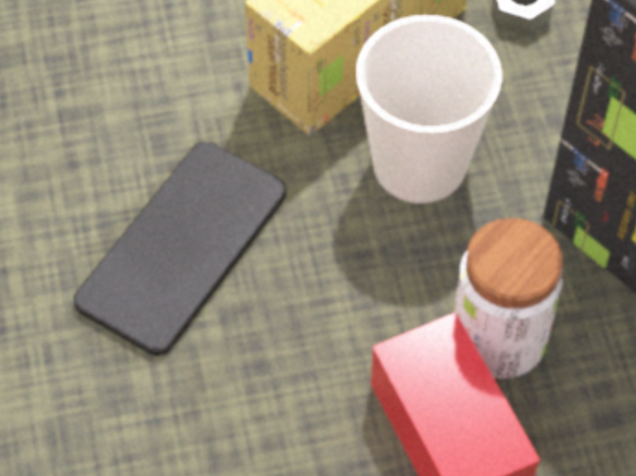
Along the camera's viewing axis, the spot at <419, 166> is 1.08 m out.
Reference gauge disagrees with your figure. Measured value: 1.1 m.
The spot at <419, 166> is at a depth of 1.1 m.
